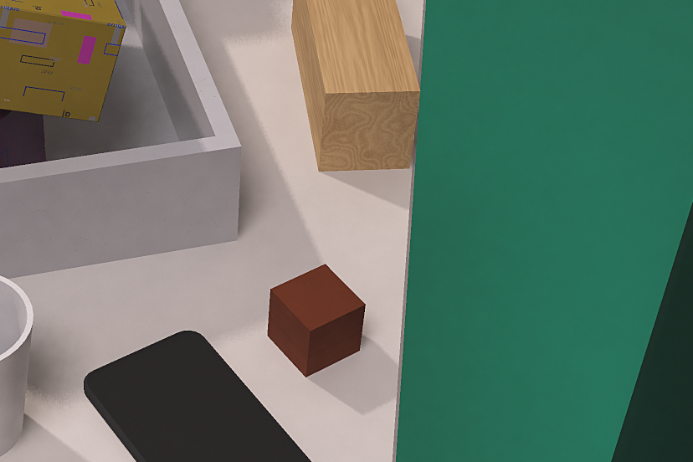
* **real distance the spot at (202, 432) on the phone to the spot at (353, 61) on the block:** 28 centimeters
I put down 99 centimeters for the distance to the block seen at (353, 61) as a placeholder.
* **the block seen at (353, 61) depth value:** 101 centimeters
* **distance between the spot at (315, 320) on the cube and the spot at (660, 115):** 144 centimeters
